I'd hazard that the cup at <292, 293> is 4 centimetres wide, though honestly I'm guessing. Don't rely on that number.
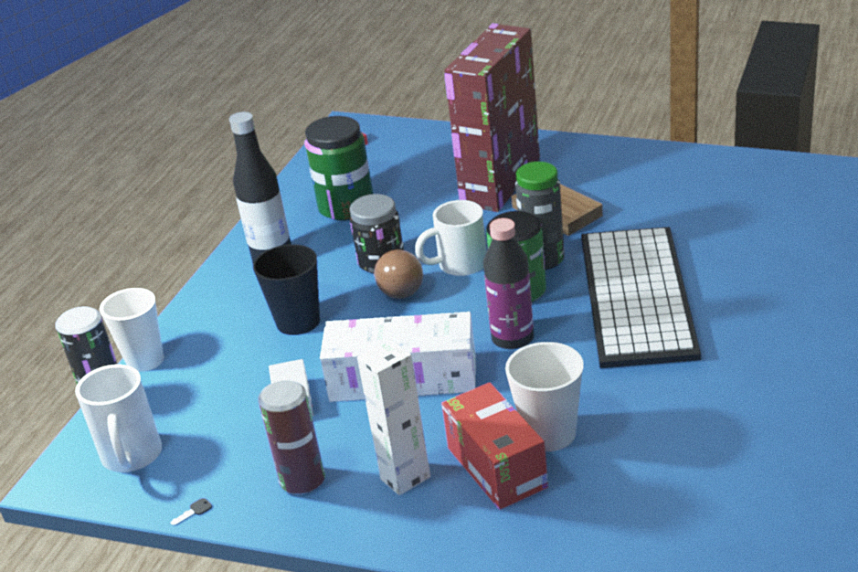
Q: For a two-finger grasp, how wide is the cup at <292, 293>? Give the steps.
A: Distance from the camera ~ 169.7 cm
Endpoints: (262, 291), (318, 288)
Apparent size = sqrt((318 - 262)**2 + (291 - 288)**2) = 56 px
Focal length ~ 1300 px
Actual size = distance from the camera * apparent size / focal length = 169.7 * 56 / 1300 = 7.3 cm
